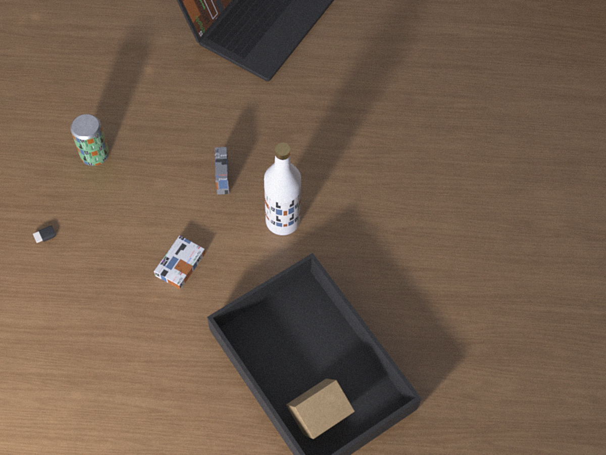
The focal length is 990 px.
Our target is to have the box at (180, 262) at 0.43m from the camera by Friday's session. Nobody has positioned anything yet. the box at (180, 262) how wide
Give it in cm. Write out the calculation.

Depth: about 212.5 cm
Opposite edges: (166, 253), (192, 271)
Size in pixels = sqrt((192 - 166)^2 + (271 - 253)^2) = 32 px
Actual size = depth * size in pixels / focal length = 212.5 * 32 / 990 = 6.9 cm
